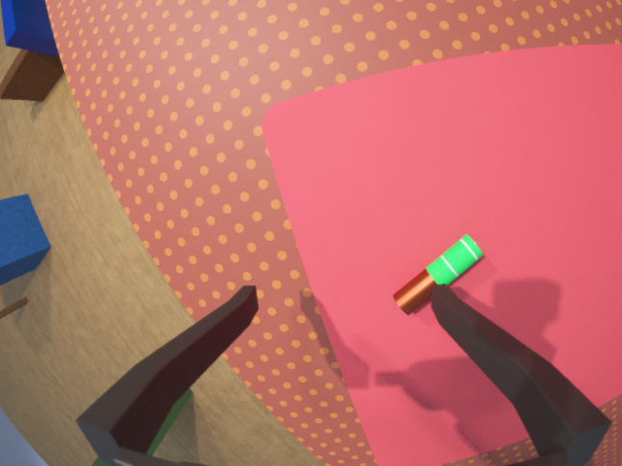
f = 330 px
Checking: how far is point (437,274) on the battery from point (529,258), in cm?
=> The segment joining point (437,274) on the battery and point (529,258) has a length of 7.8 centimetres.
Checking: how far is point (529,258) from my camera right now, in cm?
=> The depth of point (529,258) is 19.9 centimetres.
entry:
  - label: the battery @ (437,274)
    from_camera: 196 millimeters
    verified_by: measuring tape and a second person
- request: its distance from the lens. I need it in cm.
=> Along the camera's viewing axis, the battery @ (437,274) is 19.6 centimetres out.
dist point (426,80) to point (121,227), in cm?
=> The straight-line distance between point (426,80) and point (121,227) is 134.8 centimetres.
